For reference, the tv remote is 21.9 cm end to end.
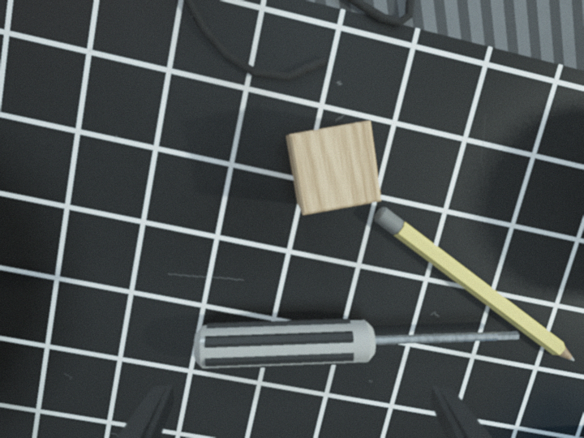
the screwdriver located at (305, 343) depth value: 18.7 cm
